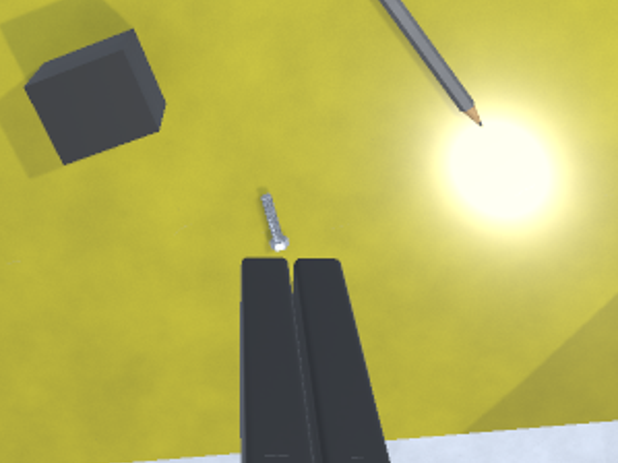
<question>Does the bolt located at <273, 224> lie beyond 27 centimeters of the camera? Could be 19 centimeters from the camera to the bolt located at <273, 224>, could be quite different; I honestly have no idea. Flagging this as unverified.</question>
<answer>yes</answer>
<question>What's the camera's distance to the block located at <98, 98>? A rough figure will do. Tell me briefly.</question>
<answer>28 centimeters or so.</answer>
